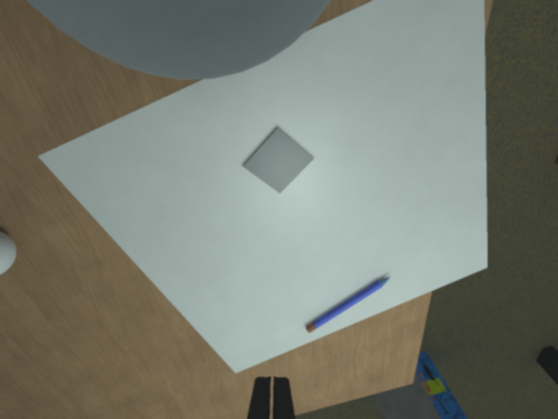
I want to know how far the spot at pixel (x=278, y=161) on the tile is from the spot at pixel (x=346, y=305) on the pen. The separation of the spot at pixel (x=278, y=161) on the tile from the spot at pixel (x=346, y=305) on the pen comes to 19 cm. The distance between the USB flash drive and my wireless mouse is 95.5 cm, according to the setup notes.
The straight-line distance between the spot at pixel (x=278, y=161) on the tile and the spot at pixel (x=346, y=305) on the pen is 19 cm.
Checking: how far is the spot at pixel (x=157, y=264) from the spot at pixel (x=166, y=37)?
The spot at pixel (x=157, y=264) and the spot at pixel (x=166, y=37) are 18.4 cm apart.
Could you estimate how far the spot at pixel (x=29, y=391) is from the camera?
The distance between the lens and the spot at pixel (x=29, y=391) is 36 cm.
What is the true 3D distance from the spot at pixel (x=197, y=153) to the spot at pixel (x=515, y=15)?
The Euclidean distance from the spot at pixel (x=197, y=153) to the spot at pixel (x=515, y=15) measures 121.5 cm.
